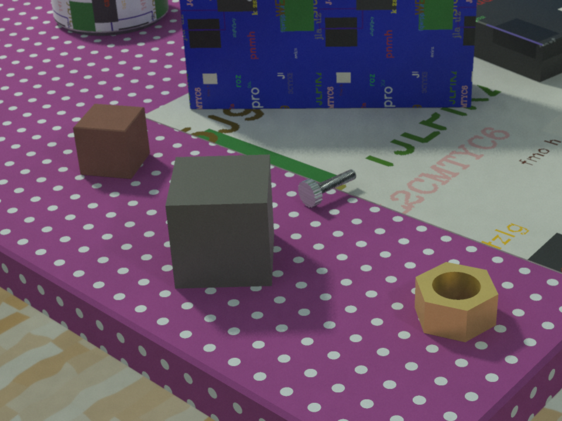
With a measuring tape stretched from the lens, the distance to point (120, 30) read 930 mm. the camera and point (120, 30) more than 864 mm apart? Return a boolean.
true
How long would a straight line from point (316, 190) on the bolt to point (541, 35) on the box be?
about 266 mm
